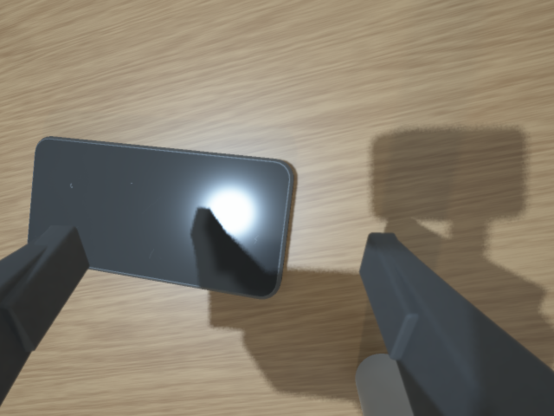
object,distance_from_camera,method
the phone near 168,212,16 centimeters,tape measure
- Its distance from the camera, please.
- 16 centimeters
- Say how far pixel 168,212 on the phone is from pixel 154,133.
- Around 4.4 centimeters
